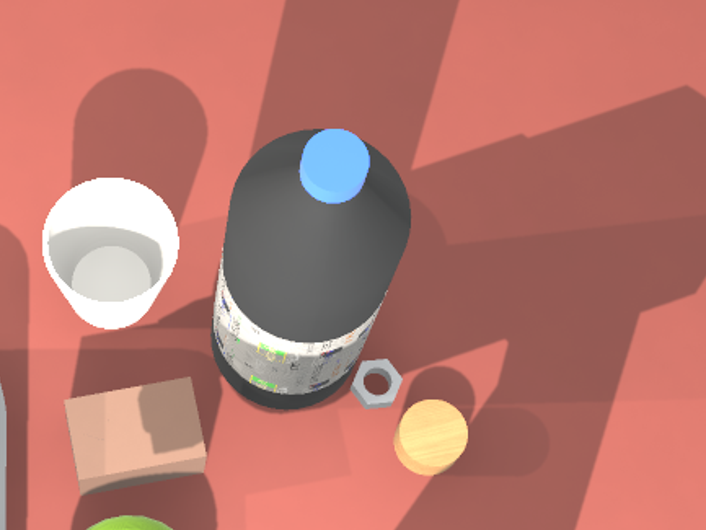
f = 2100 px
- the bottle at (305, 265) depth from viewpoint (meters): 0.982
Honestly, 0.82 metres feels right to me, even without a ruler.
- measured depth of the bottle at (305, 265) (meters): 0.982
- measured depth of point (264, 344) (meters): 1.095
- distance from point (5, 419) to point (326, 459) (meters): 0.187
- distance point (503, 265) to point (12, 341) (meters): 0.295
